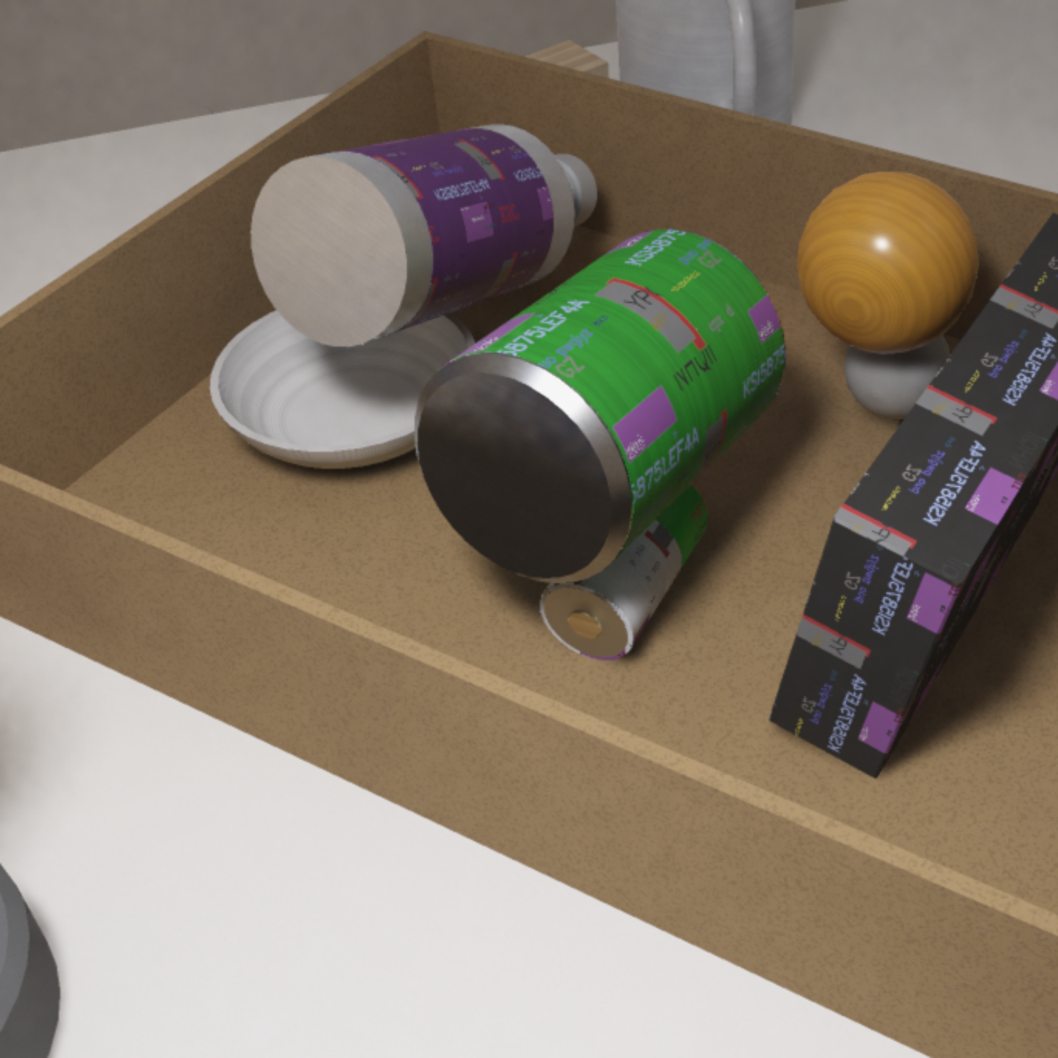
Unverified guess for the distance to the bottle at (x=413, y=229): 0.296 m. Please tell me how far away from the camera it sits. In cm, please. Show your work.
Real size ≈ 6.0 cm
Opposite edges: (409, 139), (441, 314)
Apparent size = √((441 - 409)² + (314 - 139)²) = 178 px
Focal length ≈ 1560 px
Distance = focal length · real size / apparent size = 1560 · 6.0 / 178 = 52.6 cm
